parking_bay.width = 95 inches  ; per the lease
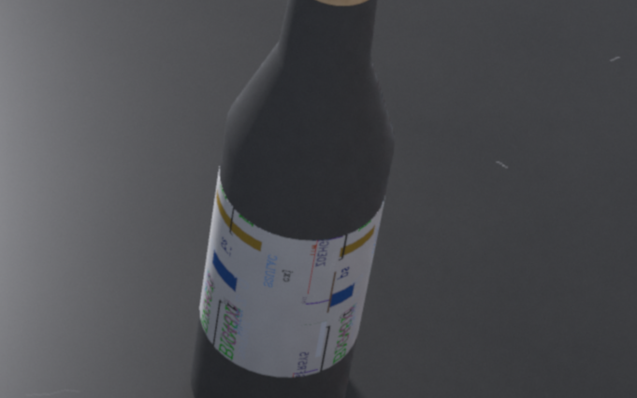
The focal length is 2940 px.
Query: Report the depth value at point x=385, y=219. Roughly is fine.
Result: 47 inches, roughly.
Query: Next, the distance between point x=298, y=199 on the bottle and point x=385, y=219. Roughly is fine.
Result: They're about 7 inches apart.
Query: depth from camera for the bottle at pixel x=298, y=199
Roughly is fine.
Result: Around 40 inches.
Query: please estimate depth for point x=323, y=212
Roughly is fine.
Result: I'd estimate 40 inches.
